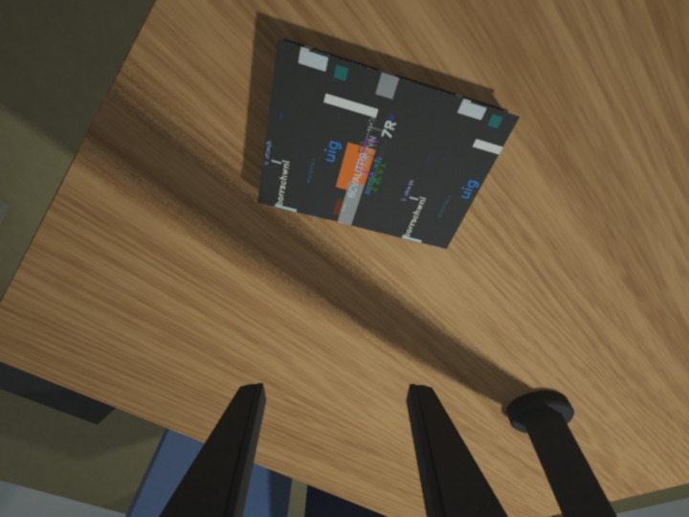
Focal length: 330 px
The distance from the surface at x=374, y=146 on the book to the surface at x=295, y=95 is 6.9 cm.
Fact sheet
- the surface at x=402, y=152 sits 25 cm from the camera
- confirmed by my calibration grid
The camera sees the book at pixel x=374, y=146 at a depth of 24.8 cm.
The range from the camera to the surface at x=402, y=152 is 25 cm.
